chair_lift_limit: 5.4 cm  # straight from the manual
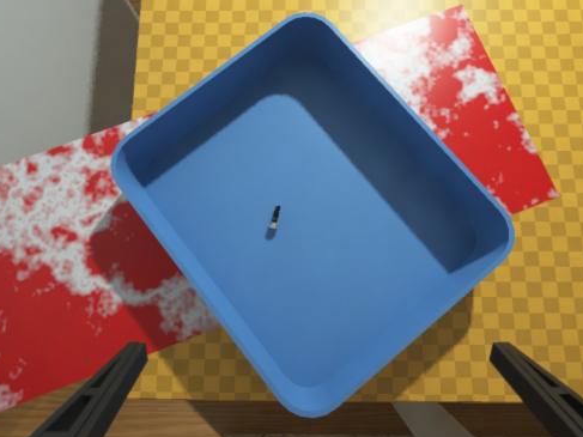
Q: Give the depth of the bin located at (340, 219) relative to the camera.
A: roughly 33.1 cm
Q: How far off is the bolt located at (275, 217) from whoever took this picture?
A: roughly 32.5 cm
